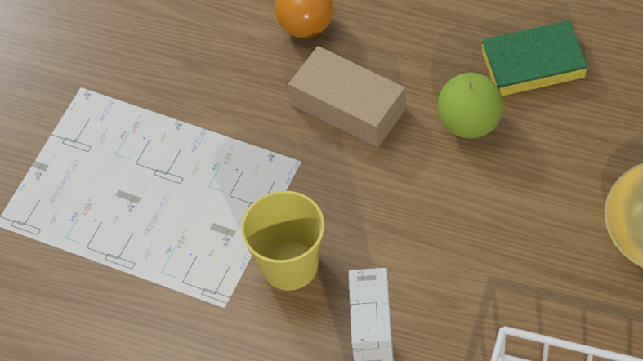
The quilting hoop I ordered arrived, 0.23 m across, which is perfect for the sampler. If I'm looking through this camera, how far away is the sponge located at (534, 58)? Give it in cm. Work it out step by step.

Physical size: about 11.5 cm
Opposite edges: (488, 68), (580, 47)
Apparent size = sqrt((580 - 488)^2 + (68 - 47)^2) = 94 px
Focal length: about 1590 px
Depth = focal length * physical size / apparent size = 1590 * 11.5 / 94 = 194.5 cm
